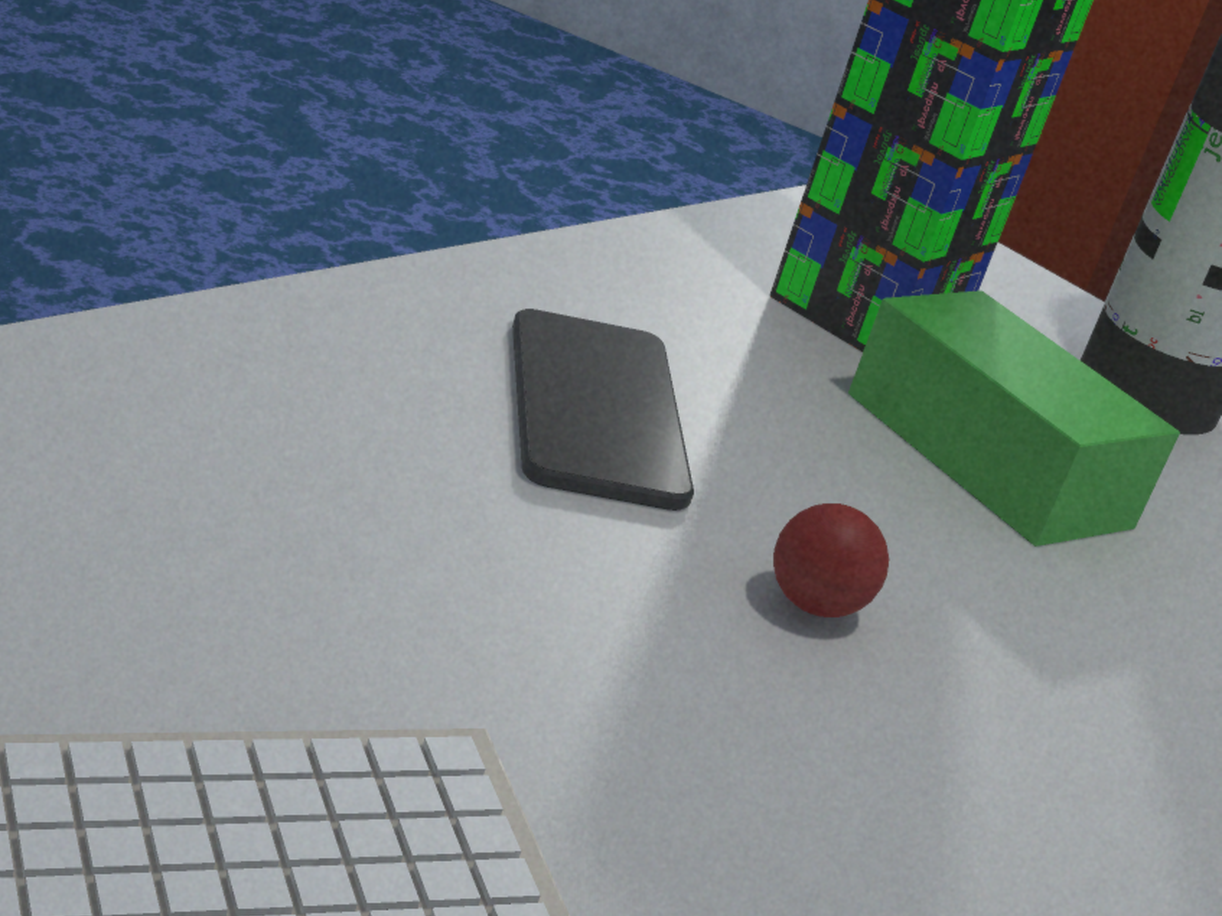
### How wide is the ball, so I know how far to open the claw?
4.3cm

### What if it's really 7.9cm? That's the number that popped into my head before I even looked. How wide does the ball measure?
4.3cm

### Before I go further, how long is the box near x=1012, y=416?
14.9cm

